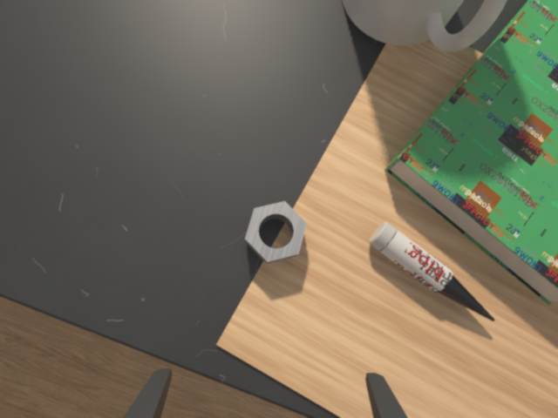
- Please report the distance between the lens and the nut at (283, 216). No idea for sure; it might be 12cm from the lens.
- 21.7cm.
